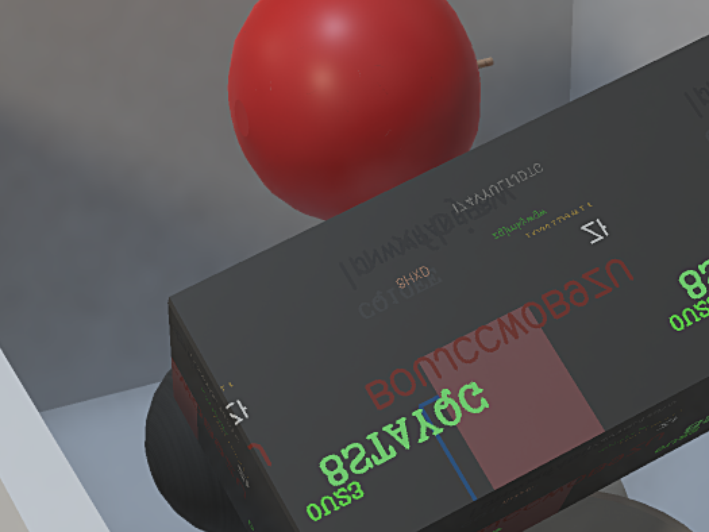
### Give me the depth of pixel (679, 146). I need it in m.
About 0.461 m.

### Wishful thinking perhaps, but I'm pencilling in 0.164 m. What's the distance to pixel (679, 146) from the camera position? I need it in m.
About 0.461 m.

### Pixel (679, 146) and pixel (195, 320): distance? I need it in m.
About 0.117 m.

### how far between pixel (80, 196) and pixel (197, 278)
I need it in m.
About 0.058 m.

